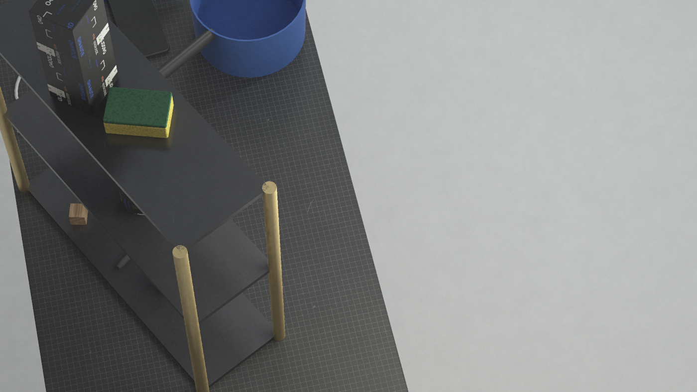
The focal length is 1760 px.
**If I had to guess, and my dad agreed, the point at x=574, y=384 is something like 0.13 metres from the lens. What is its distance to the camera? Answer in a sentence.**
Seen from the camera, the point at x=574, y=384 lies at a depth of 3.67 metres.

